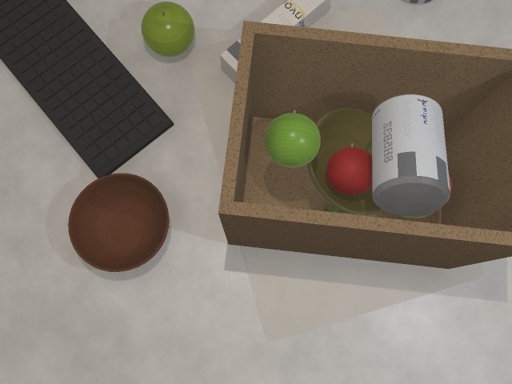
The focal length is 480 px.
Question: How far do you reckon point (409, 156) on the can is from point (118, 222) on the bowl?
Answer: about 0.395 m

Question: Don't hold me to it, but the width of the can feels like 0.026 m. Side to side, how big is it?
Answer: about 0.071 m

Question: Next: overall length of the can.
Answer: about 0.126 m

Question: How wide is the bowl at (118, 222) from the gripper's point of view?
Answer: about 0.127 m

